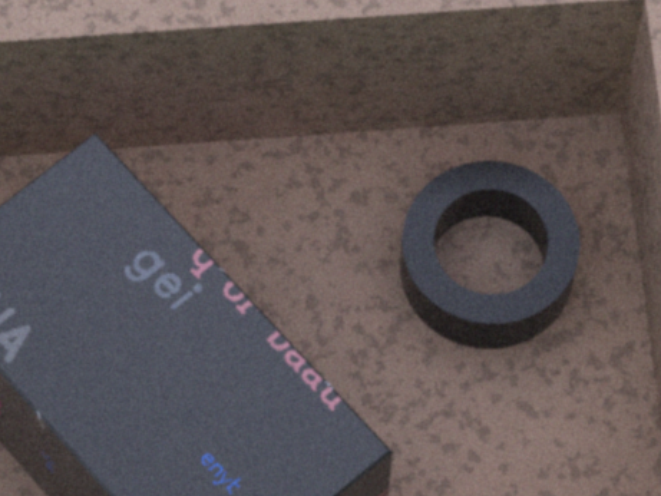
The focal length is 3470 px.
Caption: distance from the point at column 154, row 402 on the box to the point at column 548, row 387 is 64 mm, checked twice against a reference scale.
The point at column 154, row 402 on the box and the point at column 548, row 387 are 64 mm apart.
